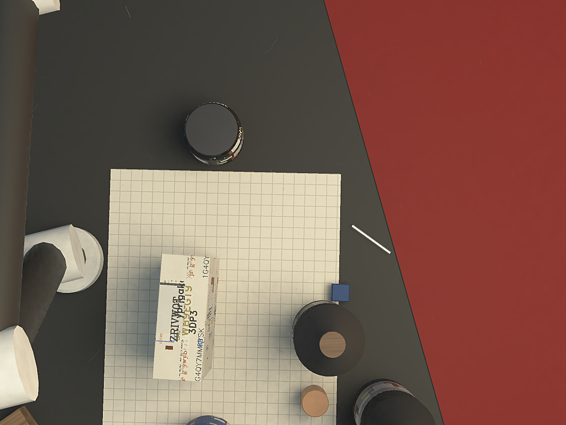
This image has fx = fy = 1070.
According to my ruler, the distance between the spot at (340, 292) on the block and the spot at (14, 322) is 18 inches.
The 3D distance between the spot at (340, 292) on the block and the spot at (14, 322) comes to 18 inches.
